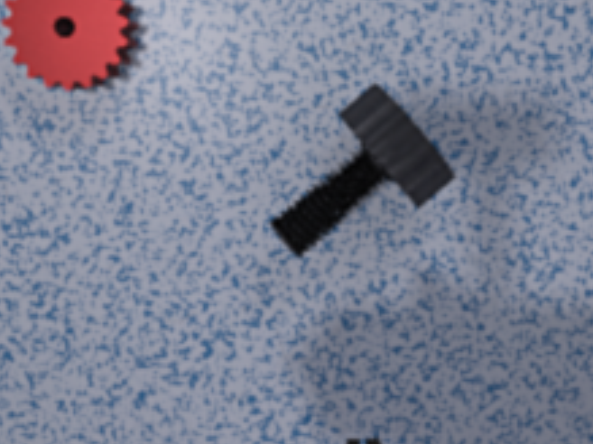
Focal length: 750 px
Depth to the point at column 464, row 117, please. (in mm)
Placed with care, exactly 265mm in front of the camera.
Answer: 265mm
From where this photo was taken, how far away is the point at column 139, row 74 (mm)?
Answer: about 261mm
